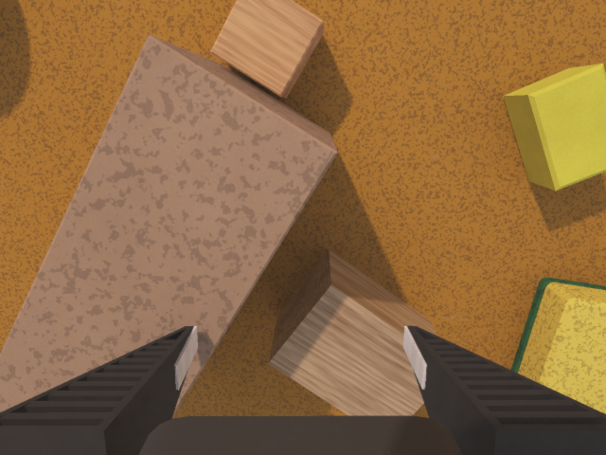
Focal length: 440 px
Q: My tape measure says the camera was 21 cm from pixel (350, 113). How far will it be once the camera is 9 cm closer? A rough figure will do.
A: 12 cm.
